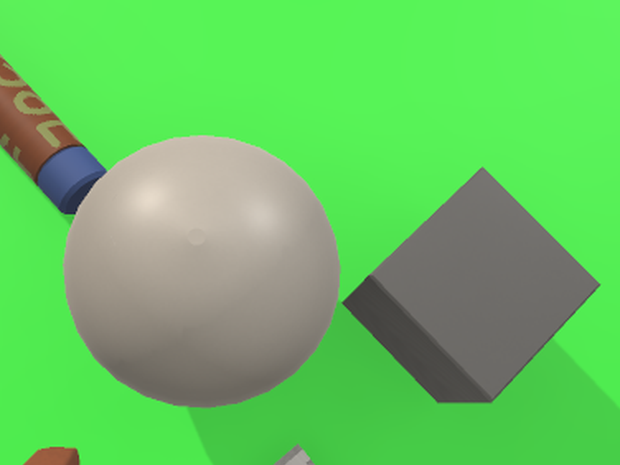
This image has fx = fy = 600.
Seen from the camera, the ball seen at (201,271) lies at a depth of 99 millimeters.
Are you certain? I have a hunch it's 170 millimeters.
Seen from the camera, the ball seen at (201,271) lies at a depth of 99 millimeters.
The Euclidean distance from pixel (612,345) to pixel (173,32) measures 149 millimeters.
